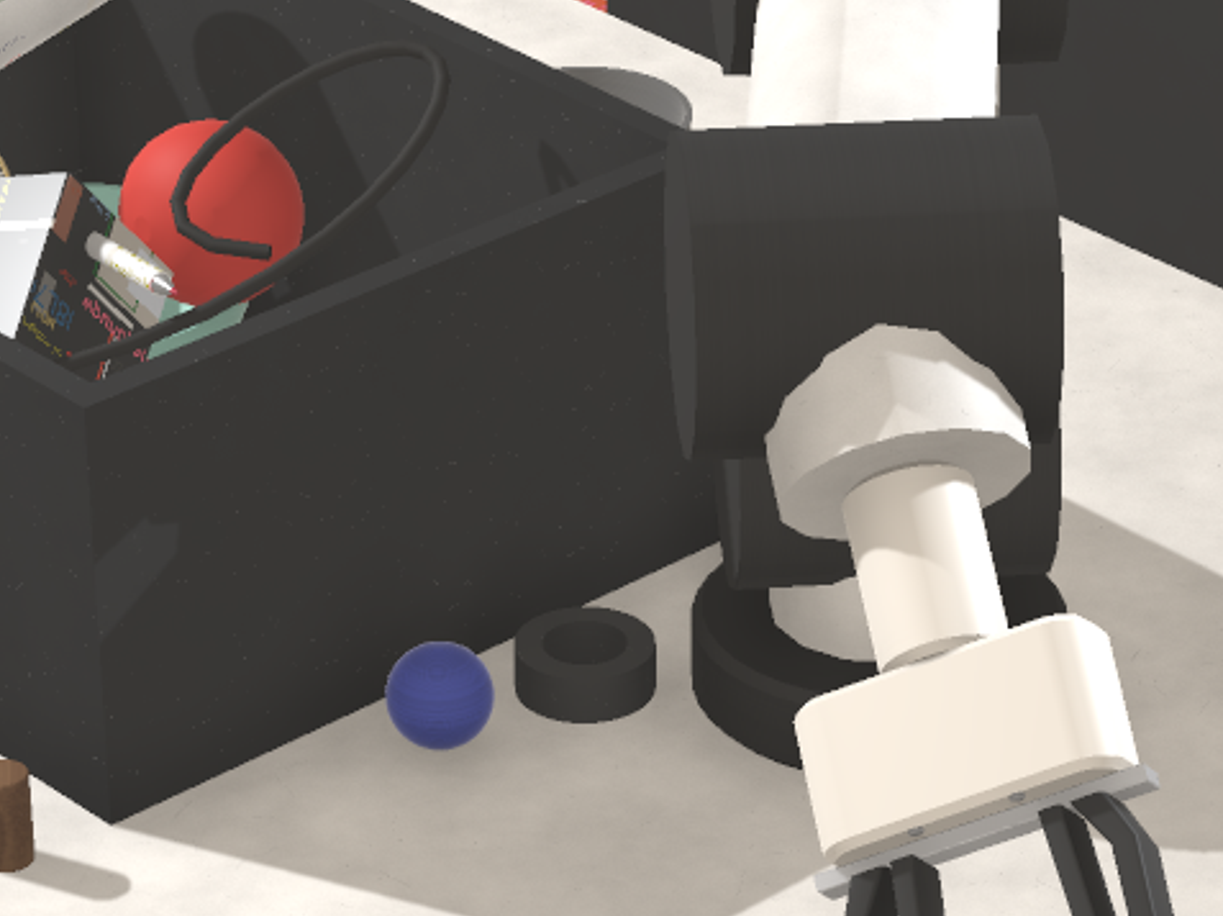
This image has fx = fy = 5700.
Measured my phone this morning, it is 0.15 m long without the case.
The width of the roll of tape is 0.05 m.
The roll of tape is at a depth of 2.1 m.
